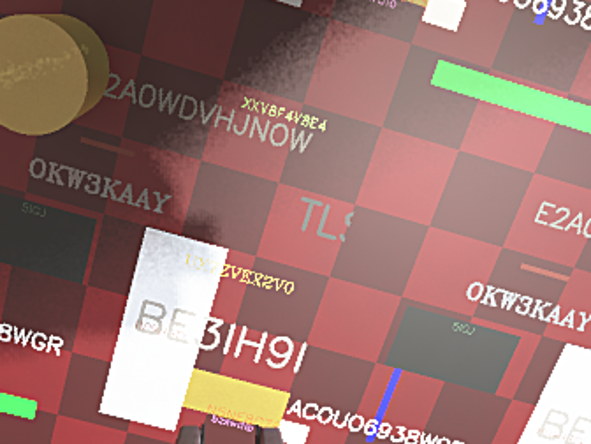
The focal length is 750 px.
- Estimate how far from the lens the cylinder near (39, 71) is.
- Along the camera's viewing axis, the cylinder near (39, 71) is 8.7 inches out.
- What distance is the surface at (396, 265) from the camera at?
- The range from the camera to the surface at (396, 265) is 11.2 inches.
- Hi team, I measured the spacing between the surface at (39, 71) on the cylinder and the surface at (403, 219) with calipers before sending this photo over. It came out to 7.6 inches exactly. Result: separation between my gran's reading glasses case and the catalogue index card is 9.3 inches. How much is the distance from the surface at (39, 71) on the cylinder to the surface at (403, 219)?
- The straight-line distance between the surface at (39, 71) on the cylinder and the surface at (403, 219) is 7.6 inches.
